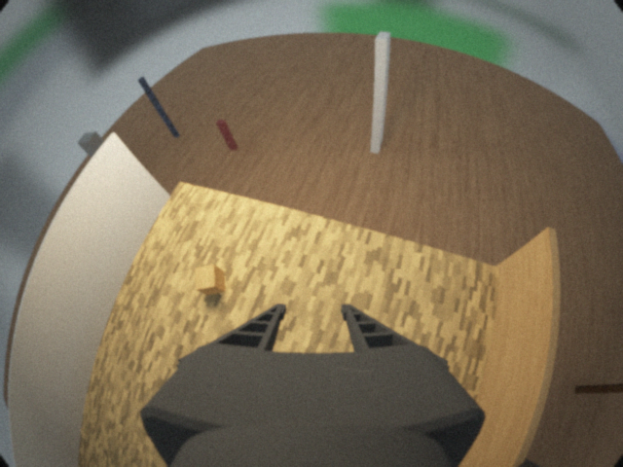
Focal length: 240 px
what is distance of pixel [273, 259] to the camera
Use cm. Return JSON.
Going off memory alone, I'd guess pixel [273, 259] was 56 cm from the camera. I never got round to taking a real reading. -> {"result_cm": 48.9}
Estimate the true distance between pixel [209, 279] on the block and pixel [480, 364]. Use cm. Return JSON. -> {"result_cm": 56.2}
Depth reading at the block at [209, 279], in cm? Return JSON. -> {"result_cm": 43.4}
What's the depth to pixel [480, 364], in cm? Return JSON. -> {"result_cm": 32.8}
